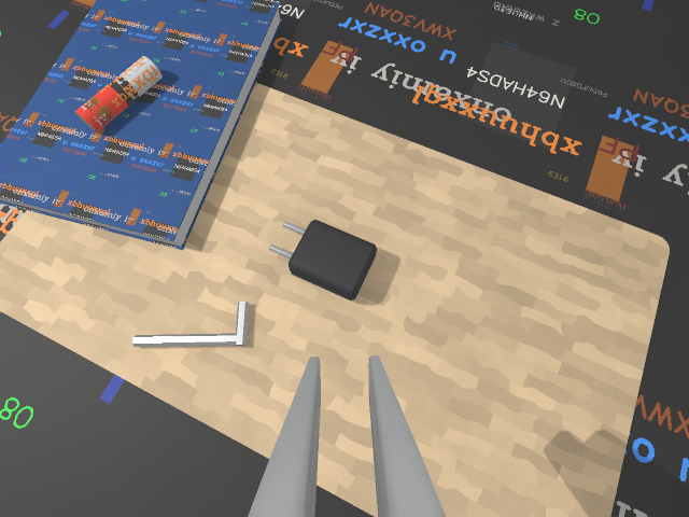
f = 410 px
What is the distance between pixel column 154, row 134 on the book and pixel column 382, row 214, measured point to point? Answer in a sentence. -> It comes to 178 millimeters.
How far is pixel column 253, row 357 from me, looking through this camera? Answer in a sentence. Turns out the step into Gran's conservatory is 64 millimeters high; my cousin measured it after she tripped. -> The depth is 261 millimeters.
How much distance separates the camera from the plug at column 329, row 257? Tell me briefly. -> About 261 millimeters.
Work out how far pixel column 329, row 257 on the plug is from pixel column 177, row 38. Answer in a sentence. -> That's roughly 231 millimeters.
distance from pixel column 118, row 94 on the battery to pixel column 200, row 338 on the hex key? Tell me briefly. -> About 187 millimeters, straight-line.
